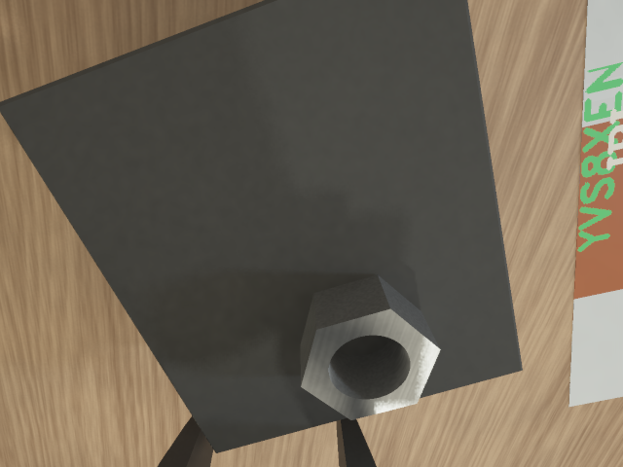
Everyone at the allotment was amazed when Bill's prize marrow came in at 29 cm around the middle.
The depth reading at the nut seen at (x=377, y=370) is 9.1 cm.
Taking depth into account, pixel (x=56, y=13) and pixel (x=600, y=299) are 20.4 cm apart.
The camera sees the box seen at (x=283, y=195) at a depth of 7.9 cm.
